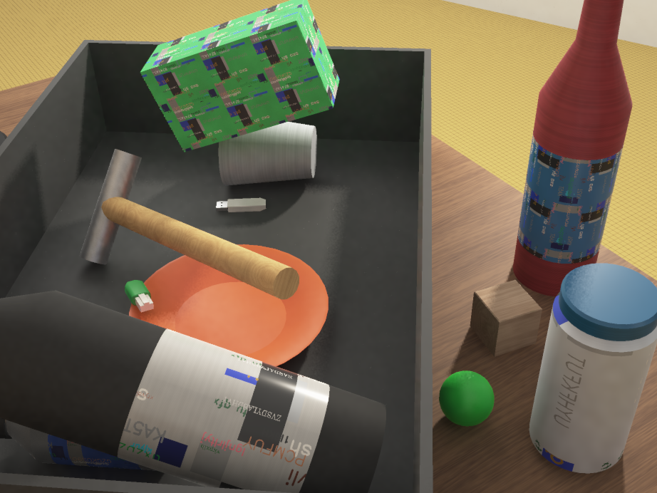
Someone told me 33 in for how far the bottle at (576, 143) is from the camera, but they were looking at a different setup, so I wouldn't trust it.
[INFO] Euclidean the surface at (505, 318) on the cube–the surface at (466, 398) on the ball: 3.7 in.
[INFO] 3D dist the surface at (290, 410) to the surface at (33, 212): 17.2 in.
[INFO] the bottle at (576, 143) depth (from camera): 26.5 in.
